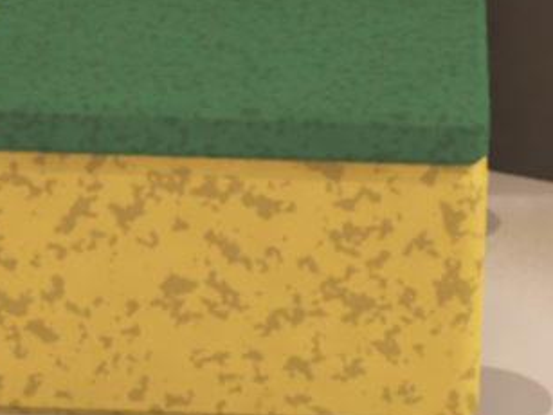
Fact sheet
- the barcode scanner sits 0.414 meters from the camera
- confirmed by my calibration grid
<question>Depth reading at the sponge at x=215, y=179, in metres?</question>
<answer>~0.299 meters</answer>
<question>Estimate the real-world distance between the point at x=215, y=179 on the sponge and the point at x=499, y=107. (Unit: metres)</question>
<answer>~0.111 meters</answer>
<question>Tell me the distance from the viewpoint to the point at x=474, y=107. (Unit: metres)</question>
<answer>~0.299 meters</answer>
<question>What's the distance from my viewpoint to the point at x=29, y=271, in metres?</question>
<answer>~0.304 meters</answer>
